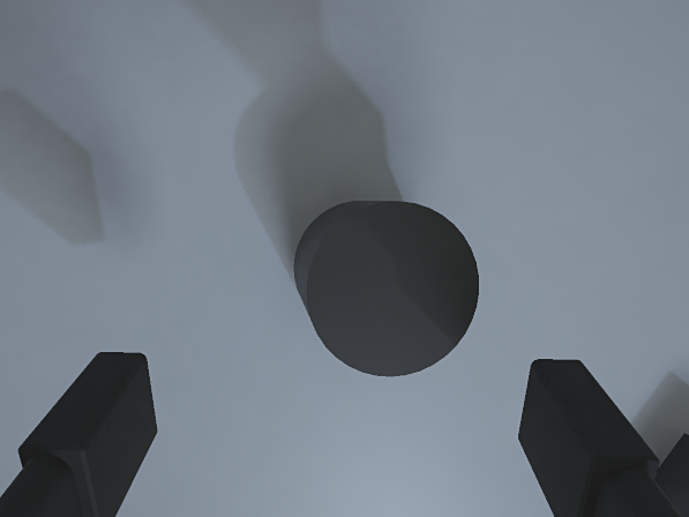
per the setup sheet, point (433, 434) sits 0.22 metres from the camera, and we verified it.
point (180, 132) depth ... 0.19 metres
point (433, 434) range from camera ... 0.22 metres
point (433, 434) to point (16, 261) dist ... 0.18 metres
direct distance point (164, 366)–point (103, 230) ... 0.06 metres
